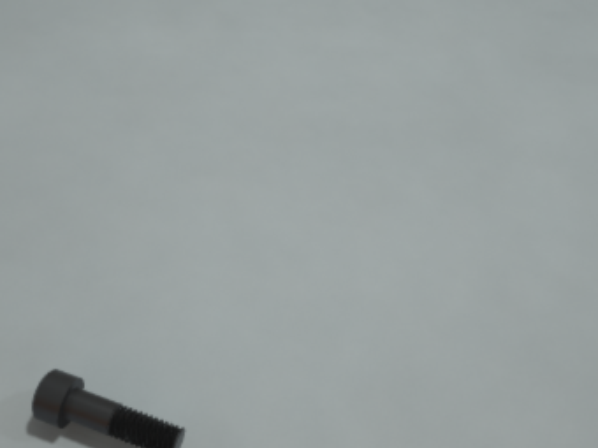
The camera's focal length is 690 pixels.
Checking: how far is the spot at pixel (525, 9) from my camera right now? 42.2 centimeters.
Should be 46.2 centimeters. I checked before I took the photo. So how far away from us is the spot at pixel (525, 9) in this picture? 46.2 centimeters.
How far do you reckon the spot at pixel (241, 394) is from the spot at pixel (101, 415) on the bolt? 5 centimeters.
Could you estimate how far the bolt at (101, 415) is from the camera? 20.1 centimeters.
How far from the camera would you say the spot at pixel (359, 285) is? 27.4 centimeters.
